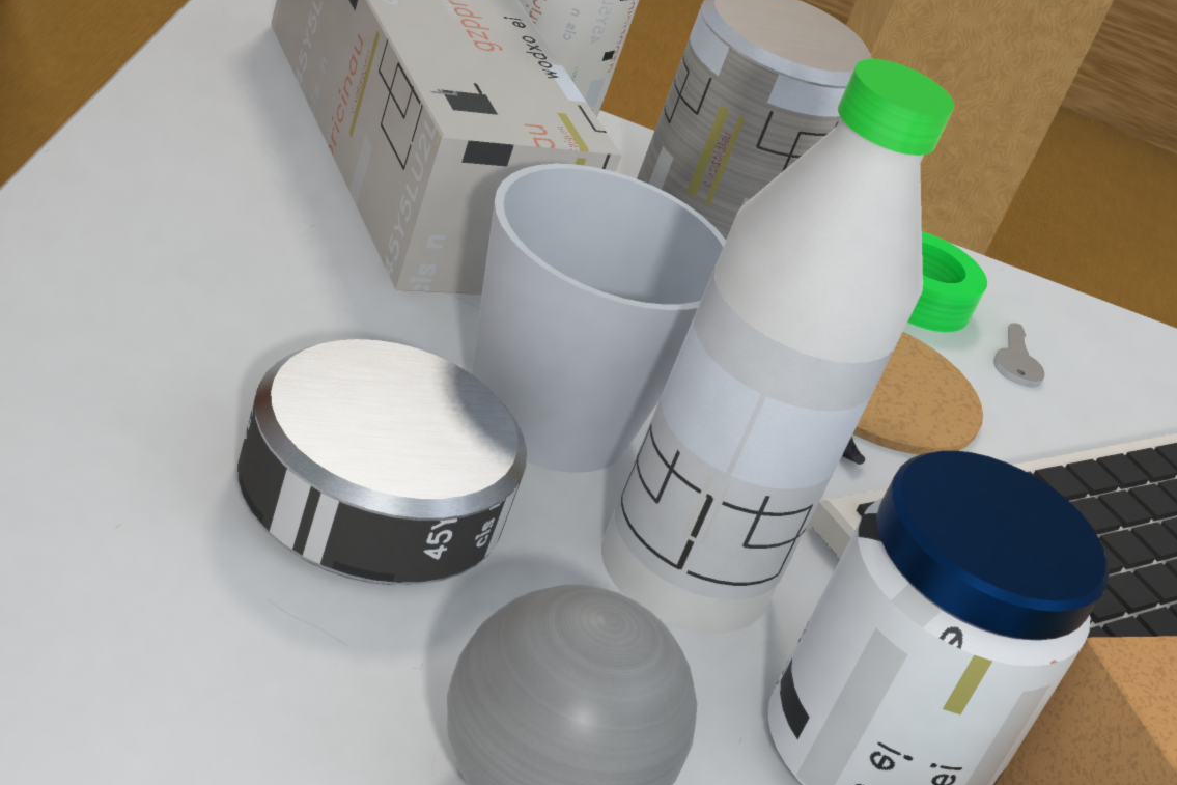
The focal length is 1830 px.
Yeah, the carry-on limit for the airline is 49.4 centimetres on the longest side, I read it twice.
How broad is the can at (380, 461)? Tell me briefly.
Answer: Close to 8.2 centimetres.
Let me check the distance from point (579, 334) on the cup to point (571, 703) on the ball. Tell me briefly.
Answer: approx 16 centimetres
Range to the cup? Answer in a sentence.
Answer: It's about 58.4 centimetres away.
